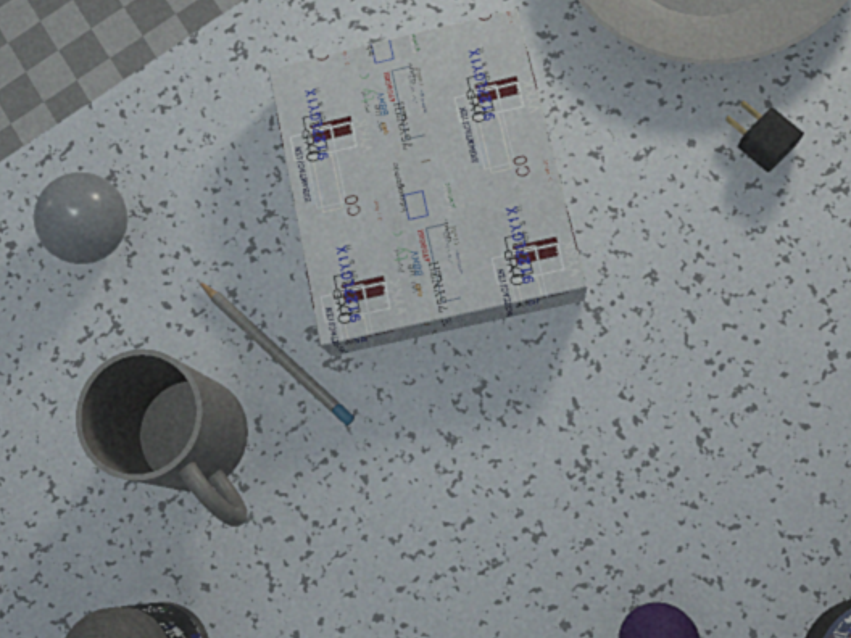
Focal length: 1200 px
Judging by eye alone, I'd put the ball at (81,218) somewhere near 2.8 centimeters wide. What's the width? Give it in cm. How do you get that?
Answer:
Distance: about 72.2 cm
Opposite edges: (34, 218), (126, 218)
Span in the image = 126 - 34 = 92 px
True span = distance * span in the image / focal length = 72.2 * 92 / 1200 = 5.5 cm
